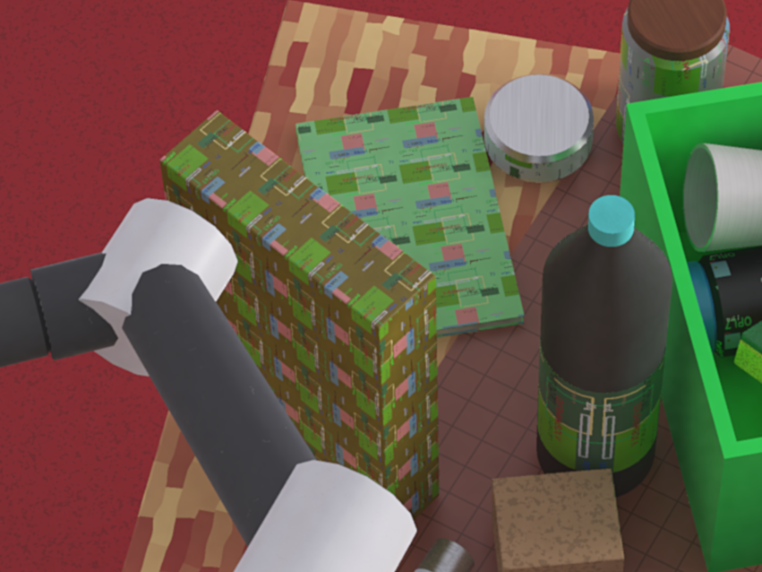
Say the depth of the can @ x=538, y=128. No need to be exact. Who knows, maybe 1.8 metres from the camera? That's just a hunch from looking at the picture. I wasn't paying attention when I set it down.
Approx. 2.4 metres
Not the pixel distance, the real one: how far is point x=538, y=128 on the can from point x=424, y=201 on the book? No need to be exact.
Approx. 0.1 metres
